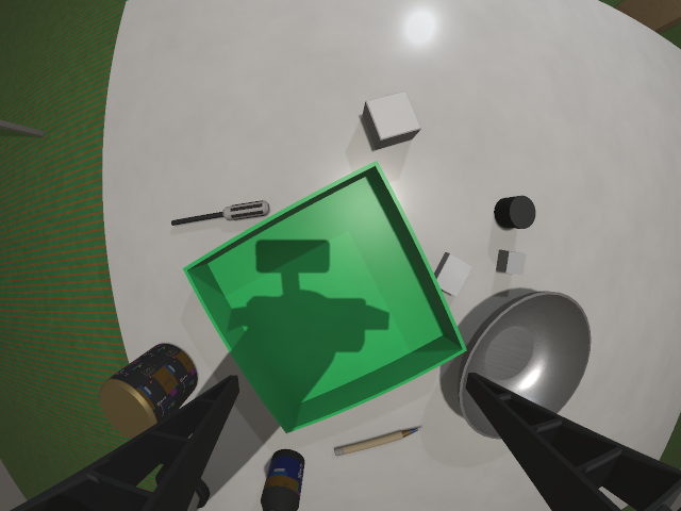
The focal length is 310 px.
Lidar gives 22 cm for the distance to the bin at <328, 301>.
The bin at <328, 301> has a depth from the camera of 22 cm.
